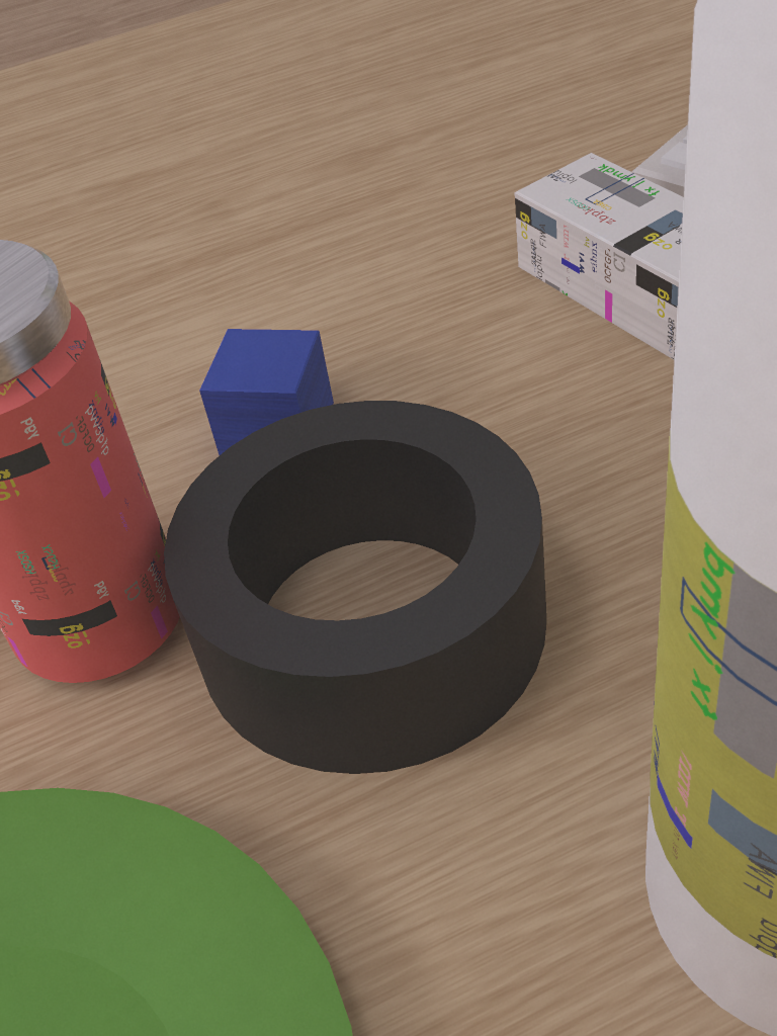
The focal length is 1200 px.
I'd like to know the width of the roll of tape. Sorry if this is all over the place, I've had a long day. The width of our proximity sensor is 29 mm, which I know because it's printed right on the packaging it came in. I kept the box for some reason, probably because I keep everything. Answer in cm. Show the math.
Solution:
Depth ~ 35.3 cm
Edge pixels: (190, 644), (542, 527)
Span in pixels = sqrt((542 - 190)**2 + (644 - 527)**2) = 371 px
True span = depth * span in pixels / focal length = 35.3 * 371 / 1200 = 10.9 cm
